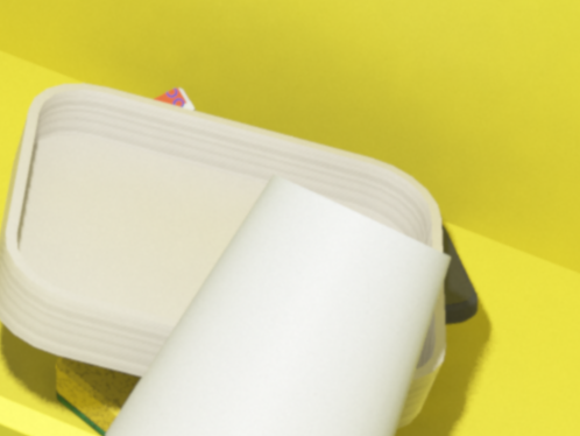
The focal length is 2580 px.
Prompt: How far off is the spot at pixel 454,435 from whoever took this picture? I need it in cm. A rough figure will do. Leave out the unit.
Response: 99

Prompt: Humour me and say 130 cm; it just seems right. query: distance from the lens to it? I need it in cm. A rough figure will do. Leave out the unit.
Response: 99

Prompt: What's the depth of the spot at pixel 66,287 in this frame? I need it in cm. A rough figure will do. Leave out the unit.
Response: 89

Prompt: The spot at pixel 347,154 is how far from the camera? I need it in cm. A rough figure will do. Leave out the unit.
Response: 96

